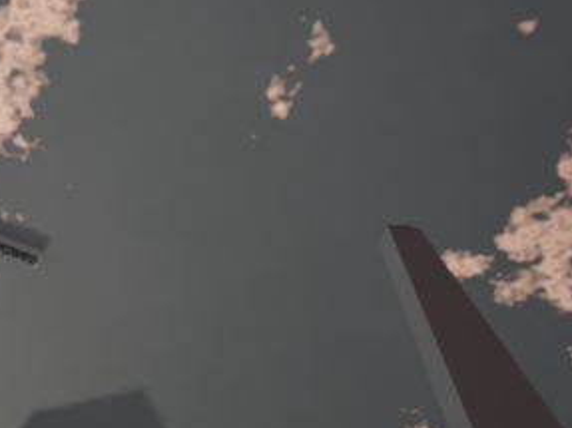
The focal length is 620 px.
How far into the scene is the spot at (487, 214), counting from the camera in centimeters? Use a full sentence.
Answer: The distance between the lens and the spot at (487, 214) is 24.9 centimeters.
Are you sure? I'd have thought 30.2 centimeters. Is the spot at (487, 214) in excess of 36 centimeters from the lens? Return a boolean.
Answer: False
